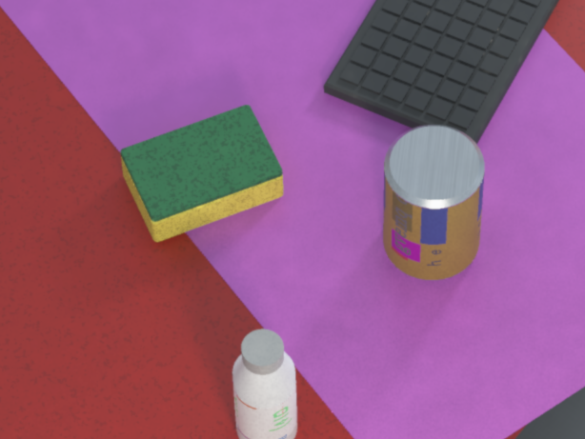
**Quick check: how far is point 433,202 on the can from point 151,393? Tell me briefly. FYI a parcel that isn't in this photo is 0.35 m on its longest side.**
Measured in 3D, the distance from point 433,202 on the can to point 151,393 is 0.26 m.

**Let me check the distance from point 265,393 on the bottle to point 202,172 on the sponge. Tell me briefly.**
Going straight from point 265,393 on the bottle to point 202,172 on the sponge covers 0.23 m.

